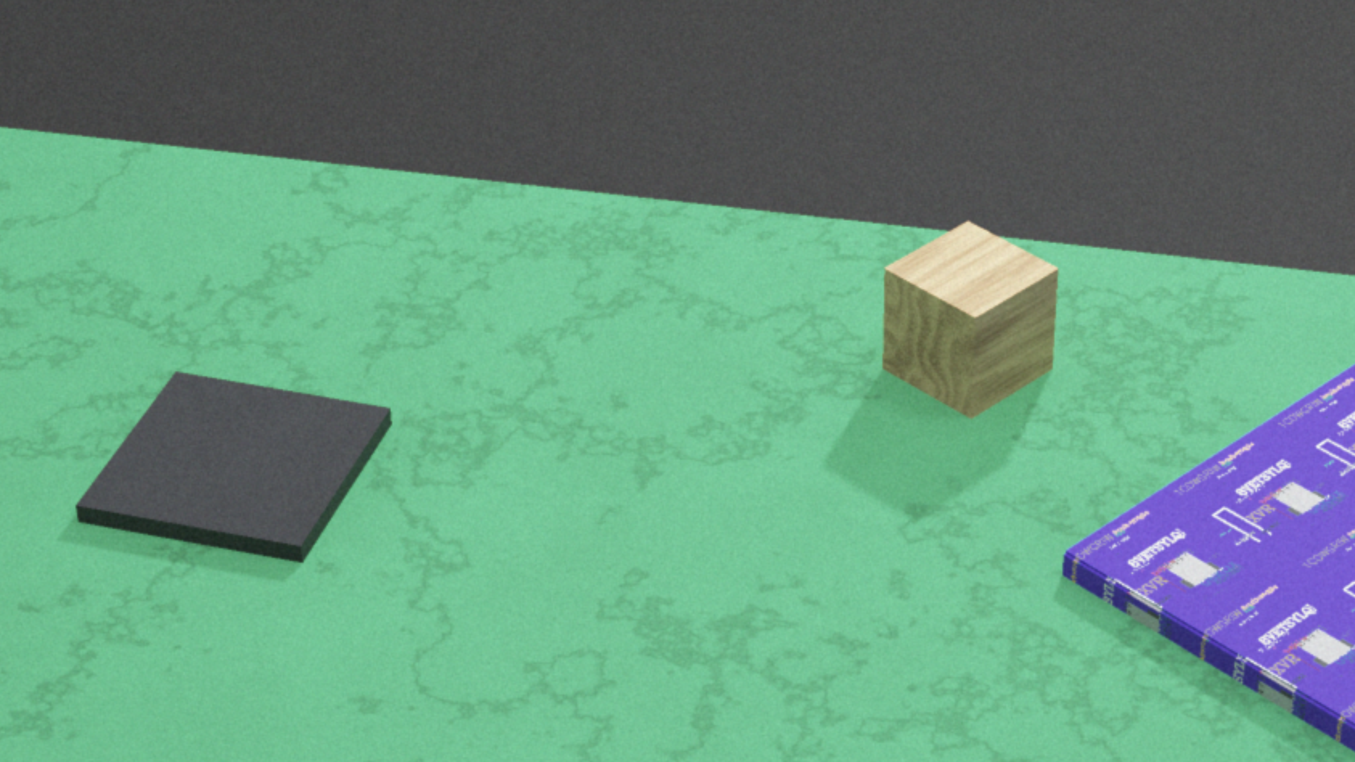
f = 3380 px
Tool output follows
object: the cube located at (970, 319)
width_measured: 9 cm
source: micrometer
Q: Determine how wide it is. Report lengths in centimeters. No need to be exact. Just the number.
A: 9
